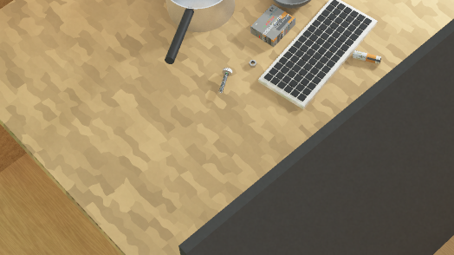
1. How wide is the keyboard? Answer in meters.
I'd put it at 0.13 meters.
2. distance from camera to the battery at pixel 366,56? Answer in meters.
Around 2.56 meters.
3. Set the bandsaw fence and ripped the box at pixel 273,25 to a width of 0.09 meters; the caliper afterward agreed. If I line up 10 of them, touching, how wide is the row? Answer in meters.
That comes to 0.9 meters.
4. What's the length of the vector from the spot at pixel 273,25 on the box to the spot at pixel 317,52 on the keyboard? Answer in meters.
I get 0.13 meters.
